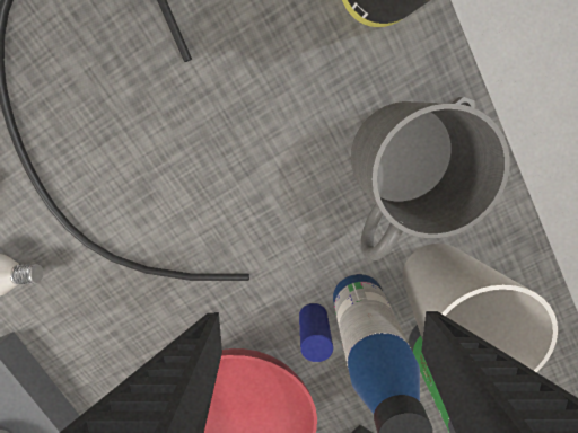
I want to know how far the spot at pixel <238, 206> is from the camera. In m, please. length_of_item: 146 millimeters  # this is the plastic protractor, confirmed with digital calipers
0.318 metres
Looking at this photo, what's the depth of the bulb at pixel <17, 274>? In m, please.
0.309 metres
